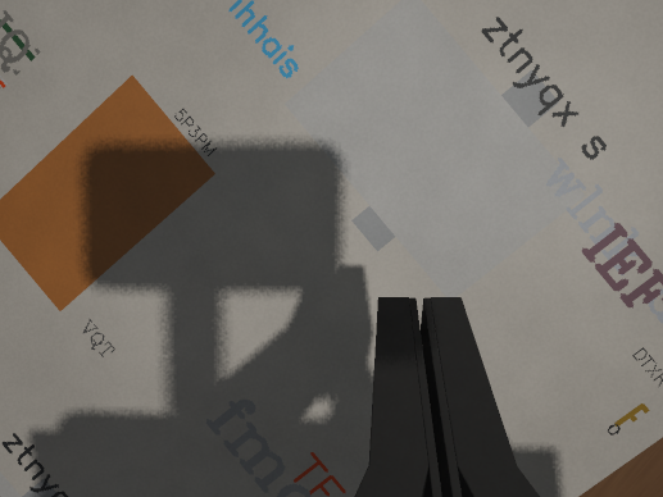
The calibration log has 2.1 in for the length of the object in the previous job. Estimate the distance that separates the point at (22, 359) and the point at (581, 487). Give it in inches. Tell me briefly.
Roughly 6.1 in.
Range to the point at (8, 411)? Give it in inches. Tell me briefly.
6.4 in, roughly.
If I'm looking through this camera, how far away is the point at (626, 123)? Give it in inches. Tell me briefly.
The depth is 5.3 in.
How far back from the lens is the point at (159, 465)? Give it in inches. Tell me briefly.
The point at (159, 465) sits about 6.3 in away.
